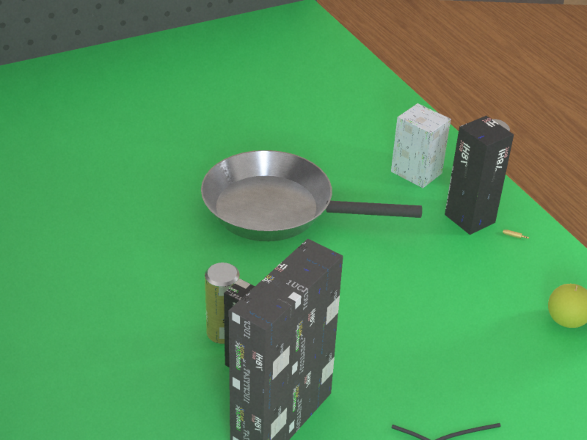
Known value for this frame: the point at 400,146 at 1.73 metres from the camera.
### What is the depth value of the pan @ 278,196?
1.71 metres

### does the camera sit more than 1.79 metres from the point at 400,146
no

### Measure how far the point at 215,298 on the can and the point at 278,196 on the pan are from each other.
0.36 metres

